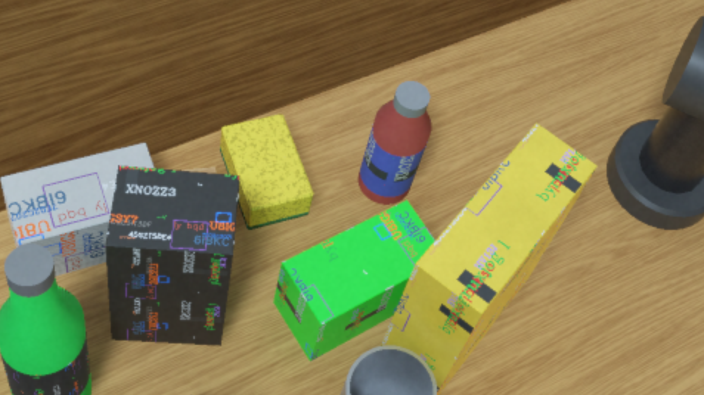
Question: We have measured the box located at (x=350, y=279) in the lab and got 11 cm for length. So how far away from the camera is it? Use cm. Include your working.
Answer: True span = 11.0 cm, as given
Edges: (284, 318), (431, 237)
Span in the image = √((431 − 284)² + (318 − 237)²) = 168 px
Focal length ≈ 1140 px
Depth = focal length × true span ÷ span in the image = 1140 × 11.0 ÷ 168 = 74.6 cm
